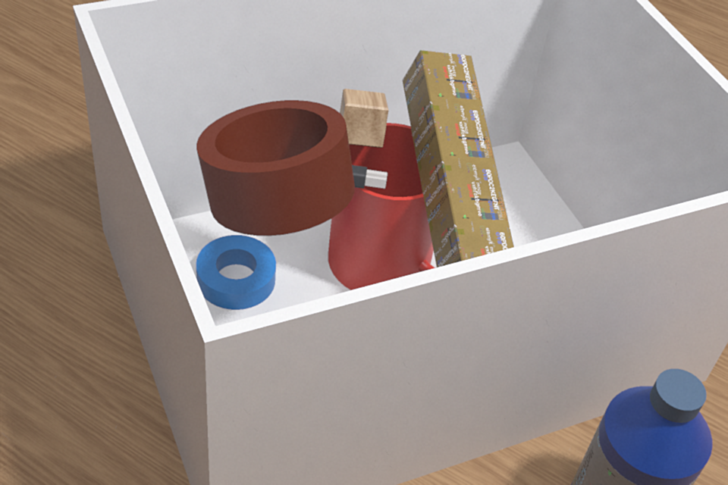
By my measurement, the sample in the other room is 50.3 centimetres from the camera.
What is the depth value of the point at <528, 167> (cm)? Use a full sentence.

The distance between the lens and the point at <528, 167> is 95.2 centimetres.

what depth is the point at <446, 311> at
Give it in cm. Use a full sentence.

The camera is separated from the point at <446, 311> by 58.2 centimetres.

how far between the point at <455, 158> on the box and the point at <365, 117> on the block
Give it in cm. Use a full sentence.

The 3D distance between the point at <455, 158> on the box and the point at <365, 117> on the block comes to 7.8 centimetres.

